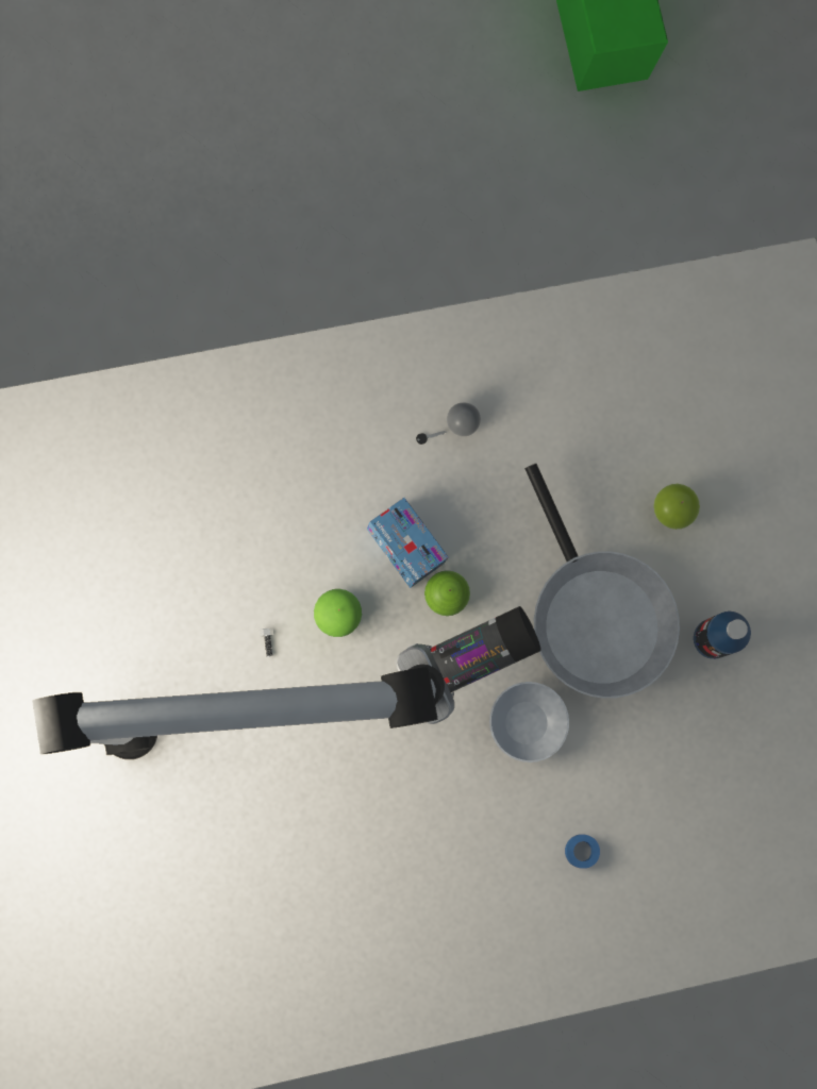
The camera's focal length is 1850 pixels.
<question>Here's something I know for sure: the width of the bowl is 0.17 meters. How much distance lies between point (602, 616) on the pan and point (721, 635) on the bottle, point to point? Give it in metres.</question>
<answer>0.28 meters.</answer>
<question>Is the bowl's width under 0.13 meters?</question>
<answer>No.</answer>
